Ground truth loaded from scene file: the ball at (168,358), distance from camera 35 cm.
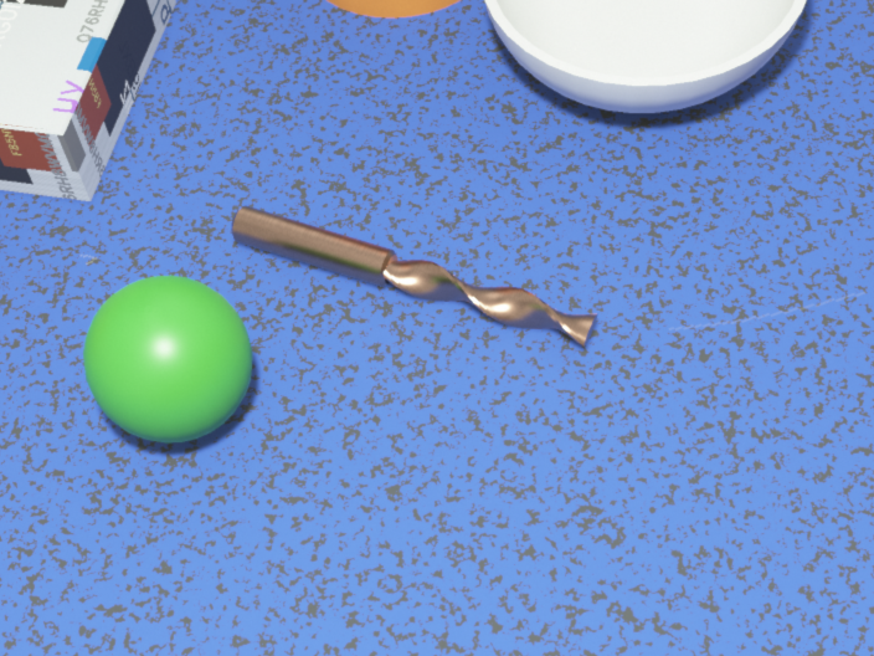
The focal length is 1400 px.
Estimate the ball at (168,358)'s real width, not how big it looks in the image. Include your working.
Distance ≈ 35.0 cm (as stated)
Edges: (83, 359), (251, 359)
Span in pixels = 251 − 83 = 168 px
True span = distance × span in pixels / focal length = 35.0 × 168 / 1400 = 4.2 cm
